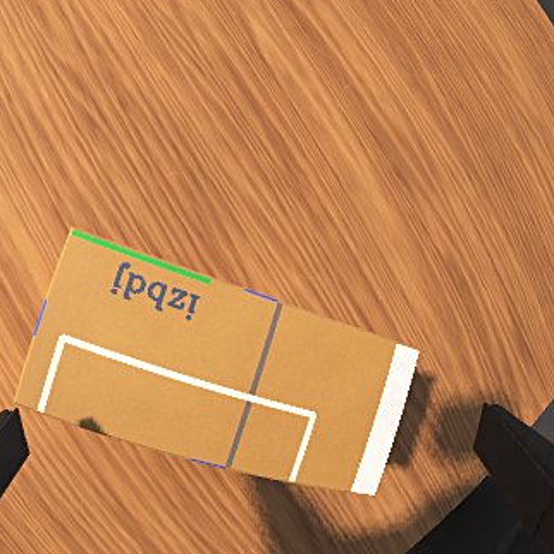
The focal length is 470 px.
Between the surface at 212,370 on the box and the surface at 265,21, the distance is 19.3 centimeters.
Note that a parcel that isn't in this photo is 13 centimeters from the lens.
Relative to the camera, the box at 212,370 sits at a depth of 12.3 centimeters.
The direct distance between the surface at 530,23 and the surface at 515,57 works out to 5.7 centimeters.
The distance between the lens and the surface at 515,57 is 29.2 centimeters.
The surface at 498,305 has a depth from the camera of 26 centimeters.
